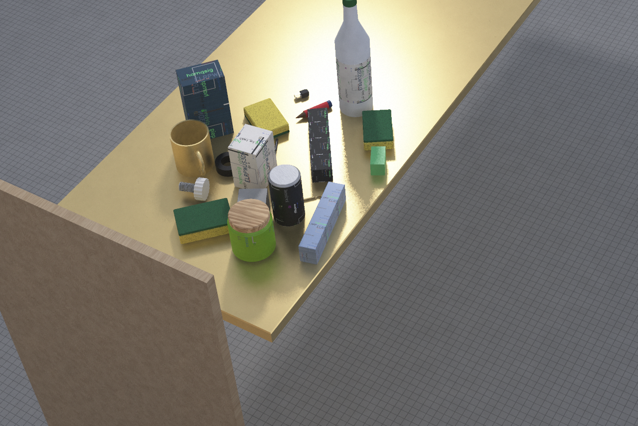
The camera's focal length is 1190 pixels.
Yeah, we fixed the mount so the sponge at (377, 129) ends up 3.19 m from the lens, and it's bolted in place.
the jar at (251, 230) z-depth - 2.86 m
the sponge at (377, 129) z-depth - 3.19 m
